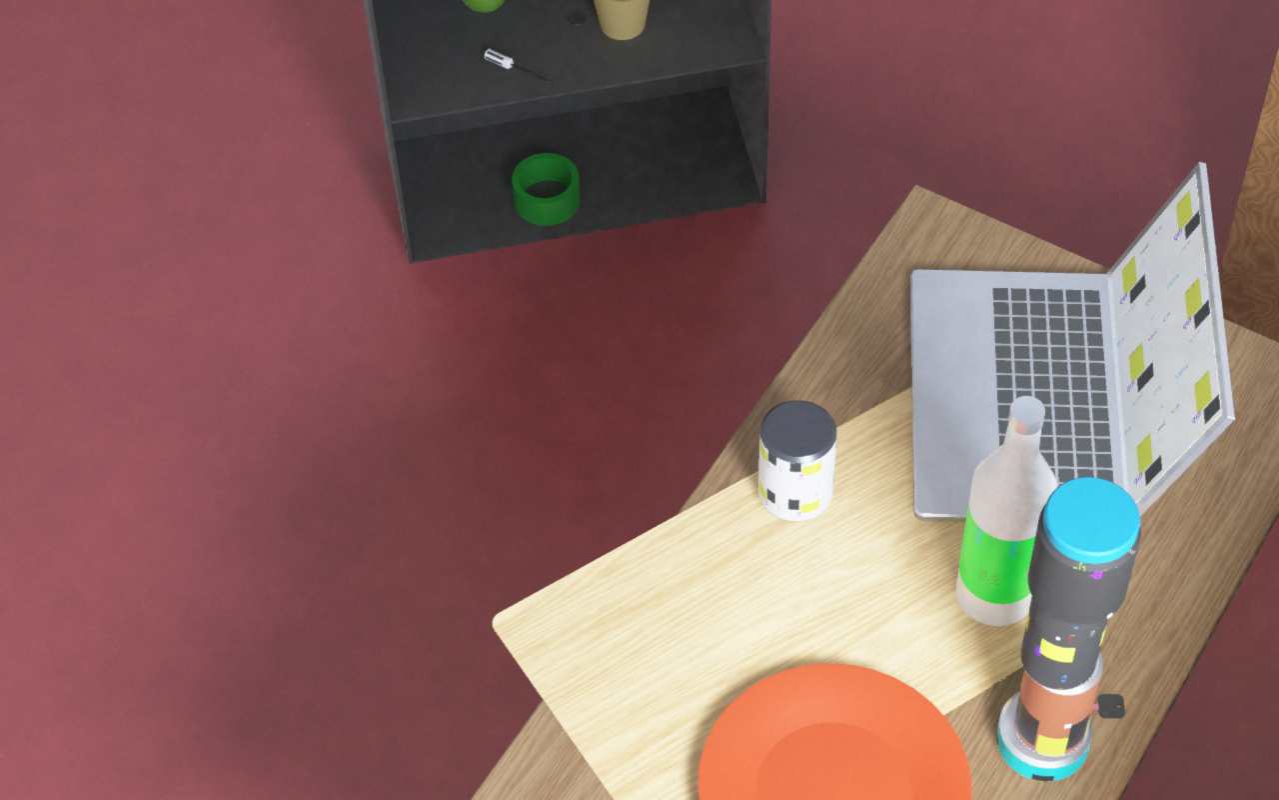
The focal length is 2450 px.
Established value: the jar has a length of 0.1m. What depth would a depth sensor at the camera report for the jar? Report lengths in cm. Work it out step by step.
Actual size = 10.0 cm (from the question)
Edges: (1066, 622), (1102, 479)
Apparent size = √((1102 − 1066)² + (622 − 479)²) = 147 px
Distance = focal length × actual size ÷ apparent size = 2450 × 10.0 ÷ 147 = 166.7 cm
